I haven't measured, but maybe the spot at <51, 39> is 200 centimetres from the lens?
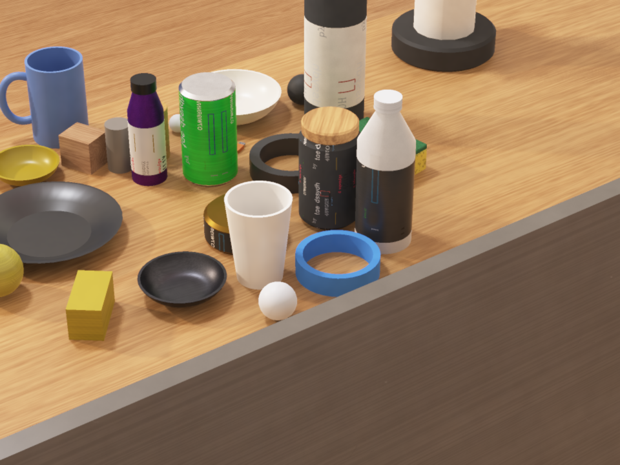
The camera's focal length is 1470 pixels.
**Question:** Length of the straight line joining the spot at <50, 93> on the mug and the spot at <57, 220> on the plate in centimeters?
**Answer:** 18 centimetres

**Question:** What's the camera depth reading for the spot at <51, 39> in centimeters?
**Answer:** 413 centimetres

